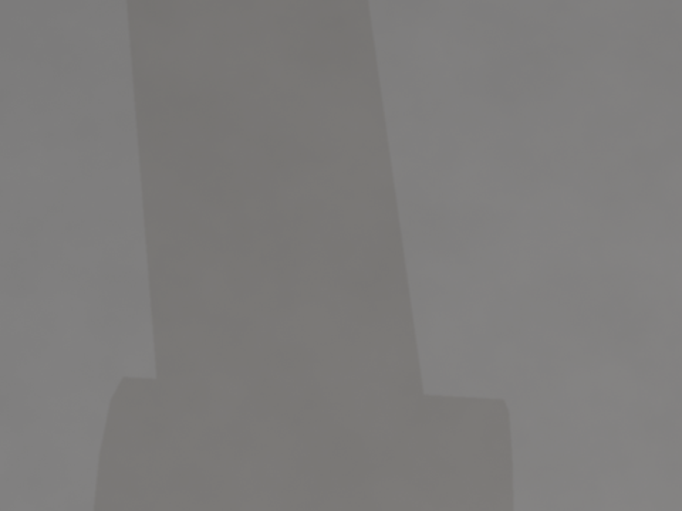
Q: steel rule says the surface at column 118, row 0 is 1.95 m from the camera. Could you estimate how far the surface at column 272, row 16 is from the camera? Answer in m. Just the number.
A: 1.94
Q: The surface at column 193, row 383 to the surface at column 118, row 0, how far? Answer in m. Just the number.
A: 0.33
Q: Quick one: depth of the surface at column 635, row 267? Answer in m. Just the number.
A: 1.86
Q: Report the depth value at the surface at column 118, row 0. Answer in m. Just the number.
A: 1.95
